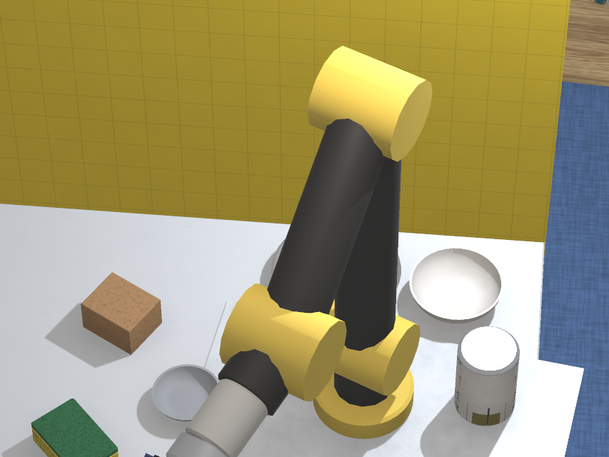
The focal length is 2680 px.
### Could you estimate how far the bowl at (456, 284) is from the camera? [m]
3.39m

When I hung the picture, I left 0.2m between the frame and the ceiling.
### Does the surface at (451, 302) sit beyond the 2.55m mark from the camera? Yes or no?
yes

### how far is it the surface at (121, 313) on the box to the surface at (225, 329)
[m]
0.52m

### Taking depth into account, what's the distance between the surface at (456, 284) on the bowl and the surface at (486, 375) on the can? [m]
0.25m

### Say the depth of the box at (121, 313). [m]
3.31m

